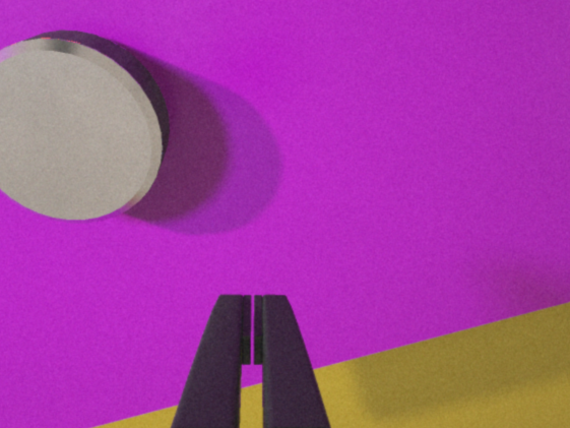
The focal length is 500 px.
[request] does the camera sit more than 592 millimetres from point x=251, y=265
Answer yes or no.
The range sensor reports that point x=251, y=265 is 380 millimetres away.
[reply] no
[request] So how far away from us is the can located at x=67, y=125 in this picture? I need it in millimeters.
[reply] 274 millimetres
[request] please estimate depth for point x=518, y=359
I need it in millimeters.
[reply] 1645 millimetres
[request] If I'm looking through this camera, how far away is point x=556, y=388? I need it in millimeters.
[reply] 1722 millimetres
